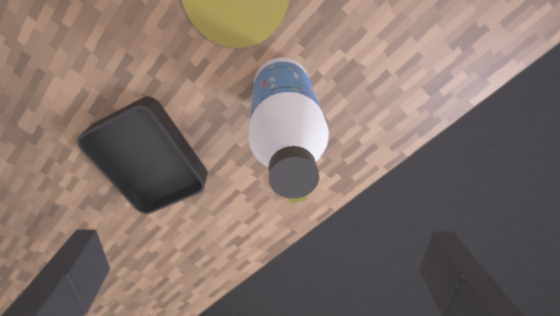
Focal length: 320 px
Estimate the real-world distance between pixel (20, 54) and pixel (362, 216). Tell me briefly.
1343 millimetres
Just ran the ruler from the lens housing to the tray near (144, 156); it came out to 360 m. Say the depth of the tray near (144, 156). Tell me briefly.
Roughly 363 millimetres. The 360 m figure must have the wrong number or unit.
